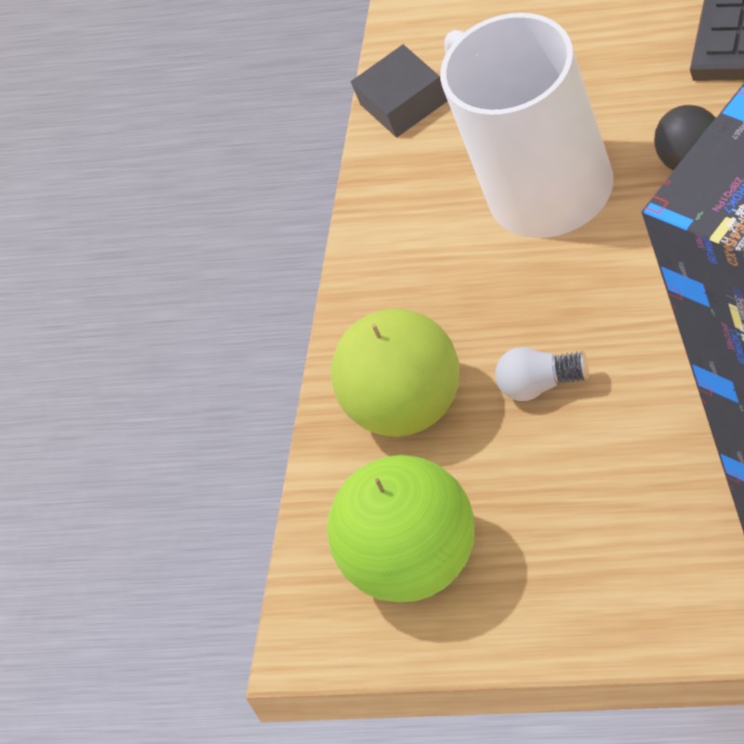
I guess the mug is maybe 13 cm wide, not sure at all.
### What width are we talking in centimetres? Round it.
7 cm

